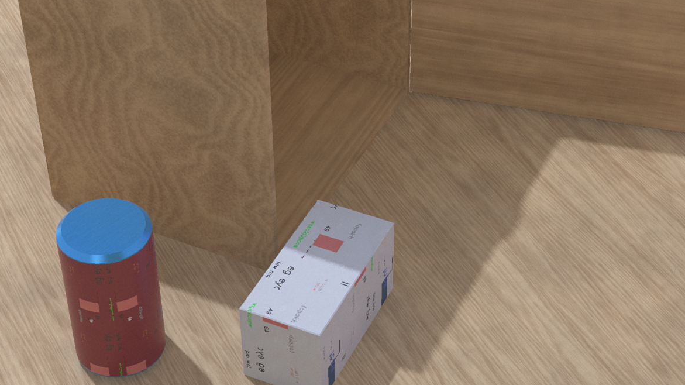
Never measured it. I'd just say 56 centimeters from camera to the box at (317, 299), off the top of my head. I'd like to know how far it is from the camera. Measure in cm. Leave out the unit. 108.6
